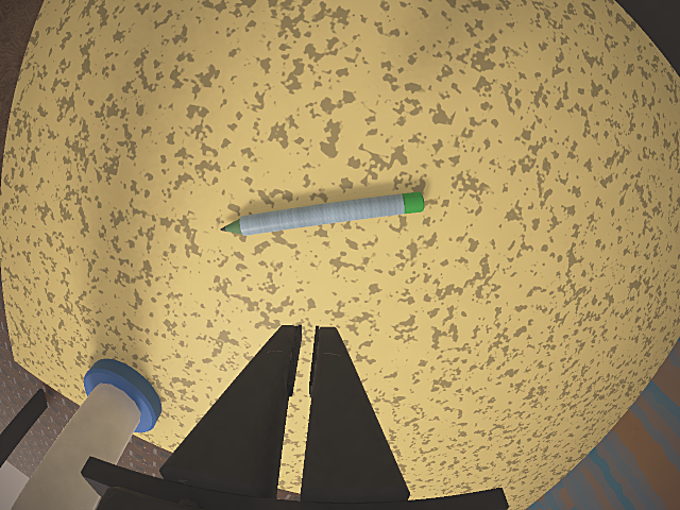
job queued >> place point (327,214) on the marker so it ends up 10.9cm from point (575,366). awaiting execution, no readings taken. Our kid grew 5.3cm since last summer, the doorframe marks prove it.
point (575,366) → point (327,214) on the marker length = 30.4cm
